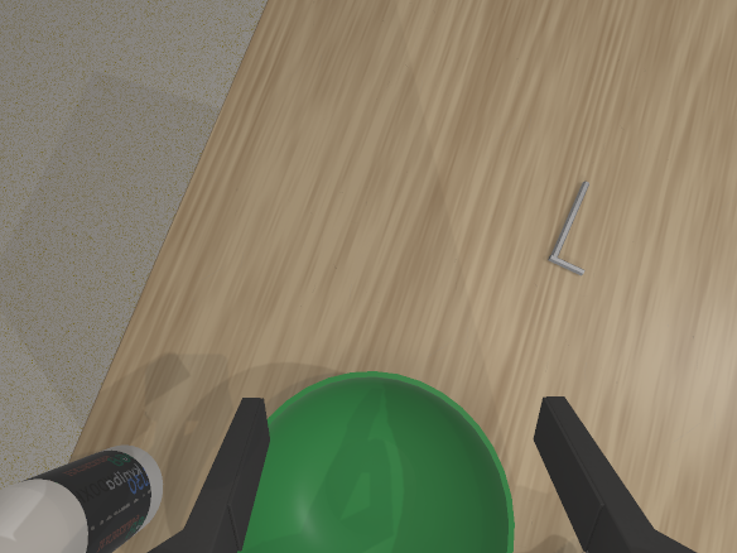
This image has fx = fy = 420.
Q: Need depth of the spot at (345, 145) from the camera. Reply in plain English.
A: Along the camera's viewing axis, the spot at (345, 145) is 30.9 centimeters out.
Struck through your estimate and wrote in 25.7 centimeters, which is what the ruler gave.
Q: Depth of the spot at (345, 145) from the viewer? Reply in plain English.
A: The depth of the spot at (345, 145) is 25.7 centimeters.
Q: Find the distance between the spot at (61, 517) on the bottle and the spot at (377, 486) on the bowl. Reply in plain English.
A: Taking depth into account, the spot at (61, 517) on the bottle and the spot at (377, 486) on the bowl are 13.8 centimeters apart.
